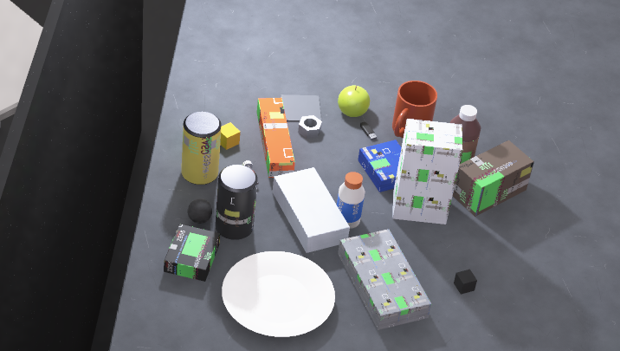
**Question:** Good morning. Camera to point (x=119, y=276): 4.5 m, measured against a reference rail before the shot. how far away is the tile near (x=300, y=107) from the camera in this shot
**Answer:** Around 3.43 m.

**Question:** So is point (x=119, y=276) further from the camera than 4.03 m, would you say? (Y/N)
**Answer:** Y.

